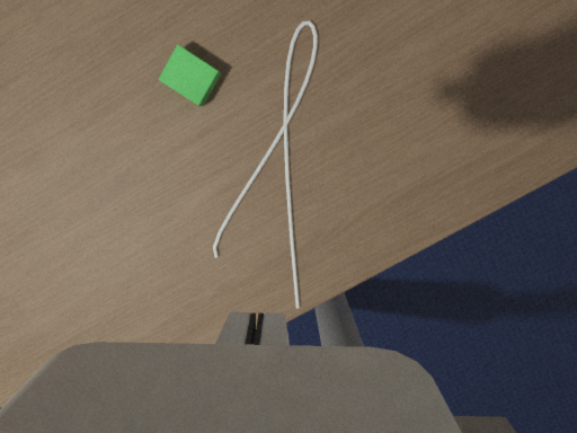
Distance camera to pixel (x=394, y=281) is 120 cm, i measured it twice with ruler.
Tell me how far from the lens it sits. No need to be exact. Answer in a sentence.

The camera is 120 cm from pixel (x=394, y=281).

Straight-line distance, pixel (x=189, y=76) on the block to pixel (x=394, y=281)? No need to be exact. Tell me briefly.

Straight line: 97 cm.

